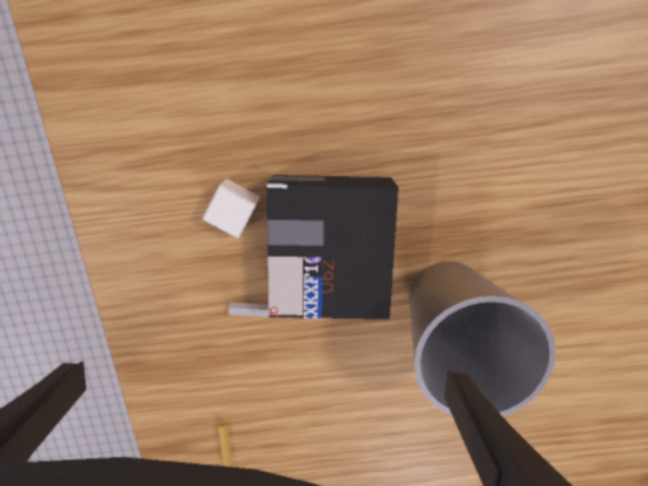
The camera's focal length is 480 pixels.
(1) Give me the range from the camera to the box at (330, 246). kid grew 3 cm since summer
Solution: 27.7 cm.
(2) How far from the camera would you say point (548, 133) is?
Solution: 29.1 cm.
